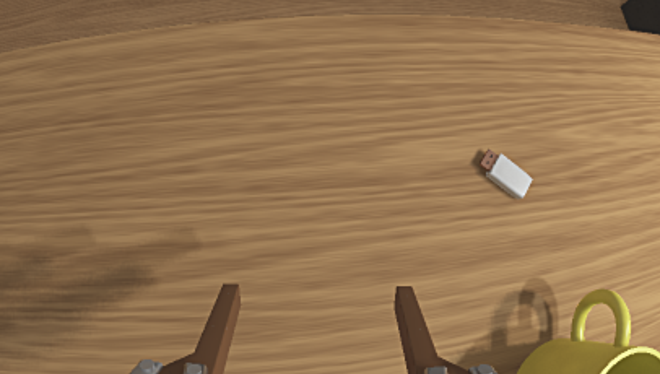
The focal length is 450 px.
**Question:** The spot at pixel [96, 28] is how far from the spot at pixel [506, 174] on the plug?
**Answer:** 113cm

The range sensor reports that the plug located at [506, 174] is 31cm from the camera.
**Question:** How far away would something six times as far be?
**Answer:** 186cm

